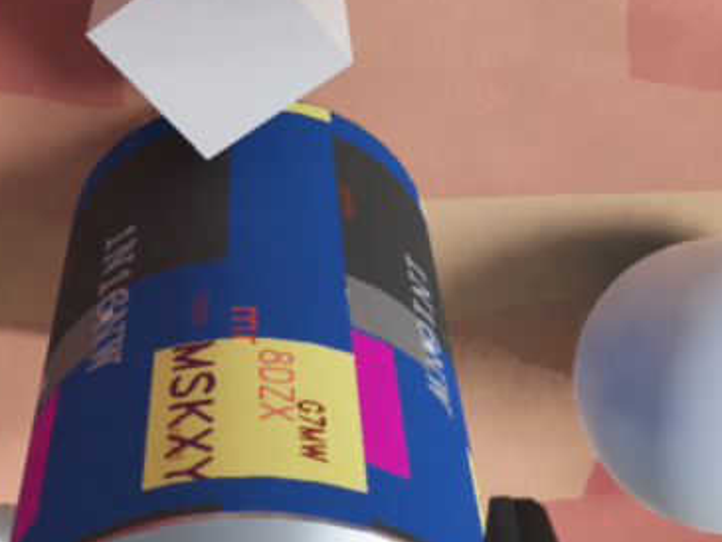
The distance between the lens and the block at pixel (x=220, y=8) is 0.19 m.
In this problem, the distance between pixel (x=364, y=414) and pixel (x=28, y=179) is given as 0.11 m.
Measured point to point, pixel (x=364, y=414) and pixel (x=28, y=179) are 0.11 m apart.
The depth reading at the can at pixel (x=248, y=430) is 0.17 m.
